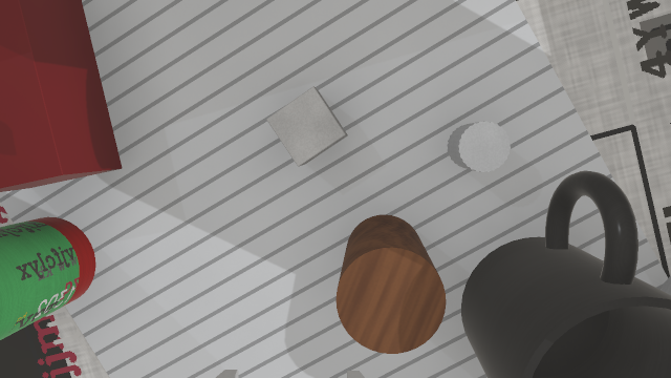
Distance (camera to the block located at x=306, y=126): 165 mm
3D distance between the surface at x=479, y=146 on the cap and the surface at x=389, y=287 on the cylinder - 60 mm
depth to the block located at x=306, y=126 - 165 mm
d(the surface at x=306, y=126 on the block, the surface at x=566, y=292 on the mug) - 95 mm
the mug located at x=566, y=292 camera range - 125 mm
